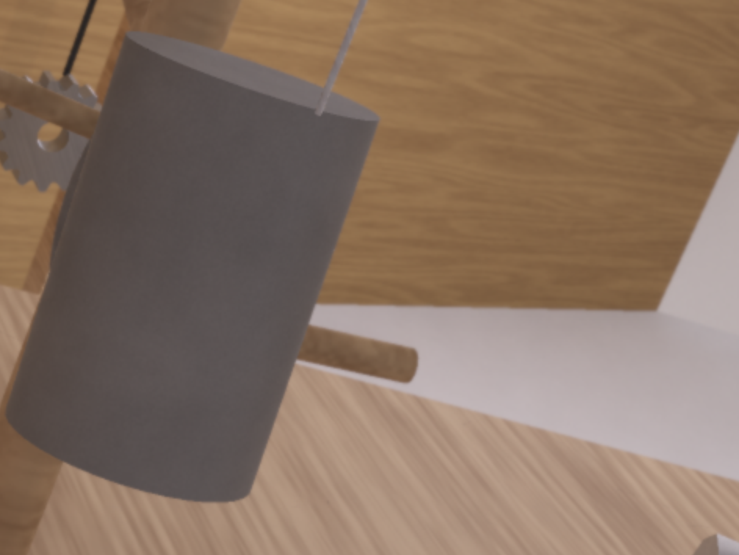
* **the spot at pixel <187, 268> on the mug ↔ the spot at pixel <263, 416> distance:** 2 inches.
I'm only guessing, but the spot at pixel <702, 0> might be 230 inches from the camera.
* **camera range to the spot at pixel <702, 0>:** 214 inches.
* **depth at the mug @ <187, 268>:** 21 inches.
